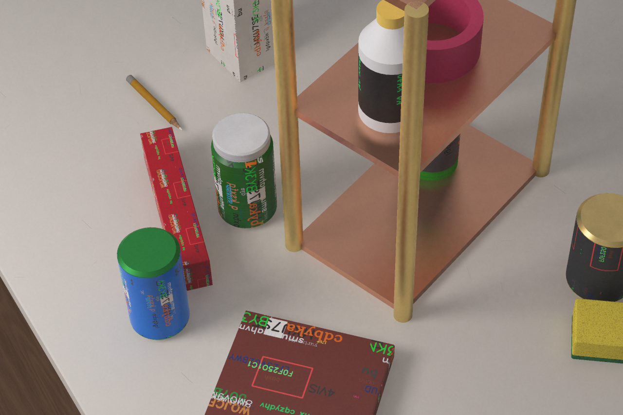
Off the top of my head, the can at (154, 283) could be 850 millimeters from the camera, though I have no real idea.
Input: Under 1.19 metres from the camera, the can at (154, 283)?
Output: no
